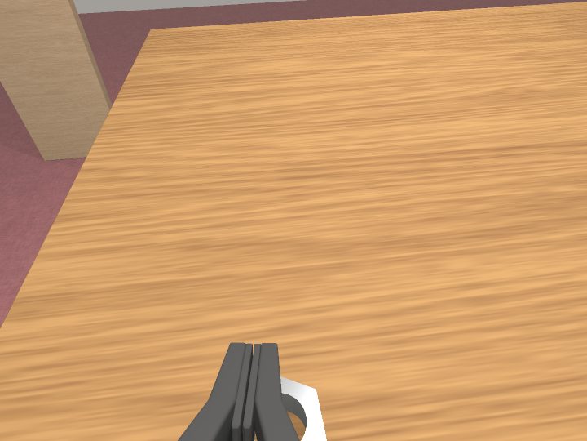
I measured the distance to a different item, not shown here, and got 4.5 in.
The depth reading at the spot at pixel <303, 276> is 10 in.
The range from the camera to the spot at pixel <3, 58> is 61 in.
